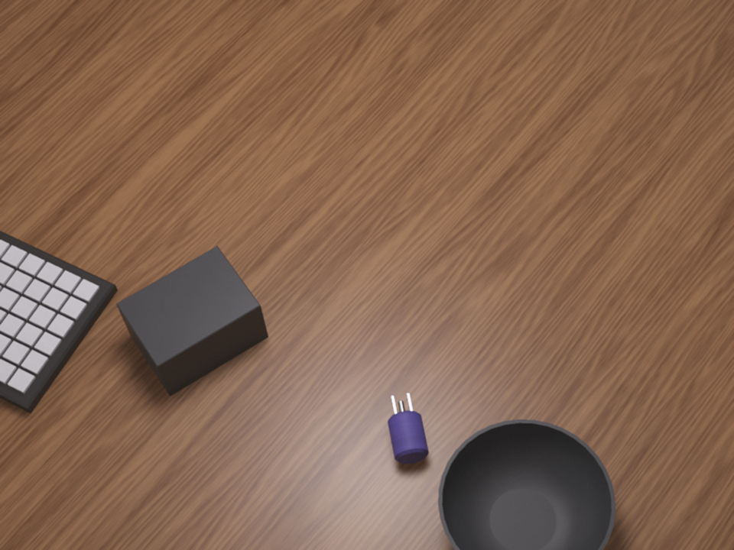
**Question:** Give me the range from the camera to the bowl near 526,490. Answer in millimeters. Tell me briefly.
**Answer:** The bowl near 526,490 has a depth from the camera of 1005mm.

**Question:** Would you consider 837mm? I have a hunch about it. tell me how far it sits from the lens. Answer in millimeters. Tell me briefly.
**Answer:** The bowl near 526,490 sits 1005mm from the camera.

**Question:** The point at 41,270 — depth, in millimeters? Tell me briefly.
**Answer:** The point at 41,270 is at a depth of 1110mm.

